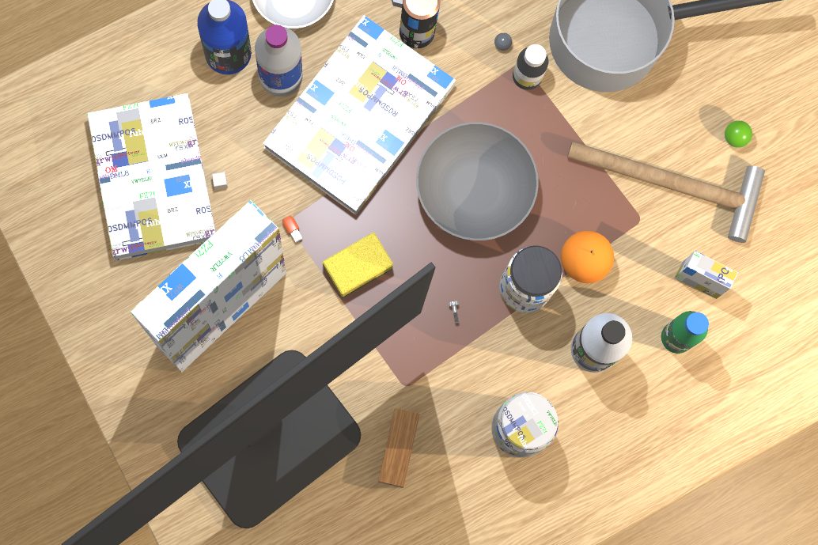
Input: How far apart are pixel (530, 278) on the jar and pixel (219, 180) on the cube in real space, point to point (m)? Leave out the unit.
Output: 0.48
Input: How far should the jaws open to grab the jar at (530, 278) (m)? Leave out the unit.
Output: 0.07
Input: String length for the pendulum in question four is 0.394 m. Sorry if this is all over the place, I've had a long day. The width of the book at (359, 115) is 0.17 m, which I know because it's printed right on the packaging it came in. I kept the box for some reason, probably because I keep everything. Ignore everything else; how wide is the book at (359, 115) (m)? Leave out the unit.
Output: 0.17
